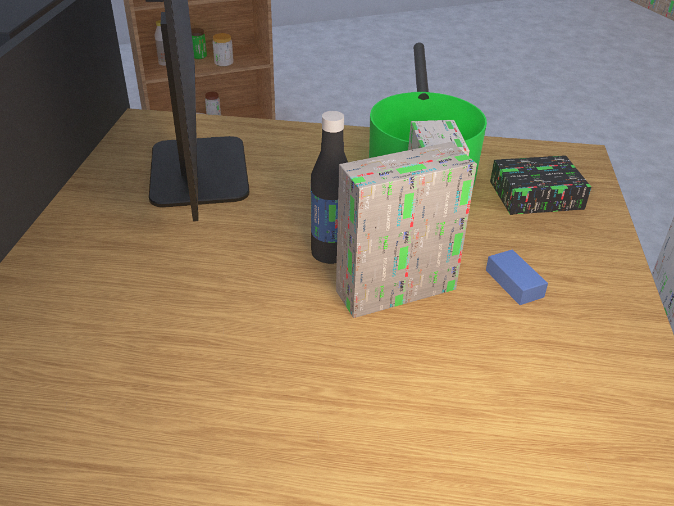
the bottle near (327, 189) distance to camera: 96.8 centimeters.
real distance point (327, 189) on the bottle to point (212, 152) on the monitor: 40 centimeters.
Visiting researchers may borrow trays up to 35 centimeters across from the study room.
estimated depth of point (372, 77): 350.4 centimeters.
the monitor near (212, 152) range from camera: 128.8 centimeters.
